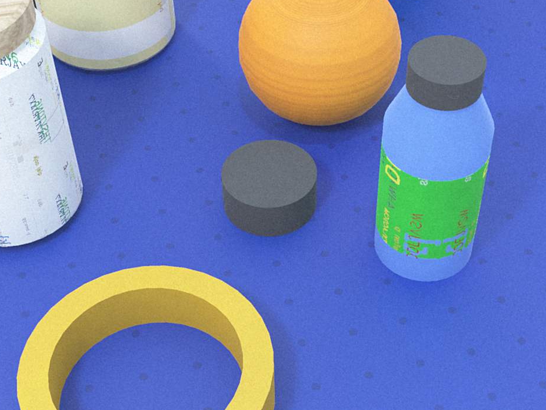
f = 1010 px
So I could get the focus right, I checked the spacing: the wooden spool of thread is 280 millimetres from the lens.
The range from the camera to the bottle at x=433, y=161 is 395 millimetres.
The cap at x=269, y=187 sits 464 millimetres from the camera.
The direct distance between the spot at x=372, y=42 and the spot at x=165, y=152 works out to 118 millimetres.
